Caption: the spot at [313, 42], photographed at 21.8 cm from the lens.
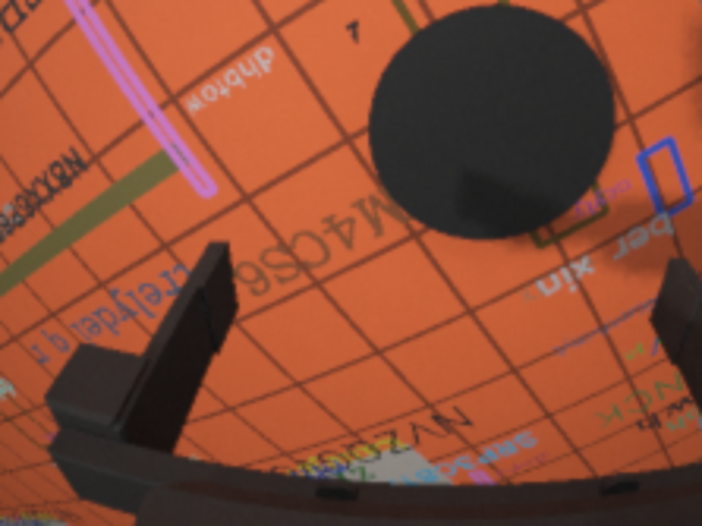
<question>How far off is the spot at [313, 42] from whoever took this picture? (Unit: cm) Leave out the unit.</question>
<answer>21.8</answer>
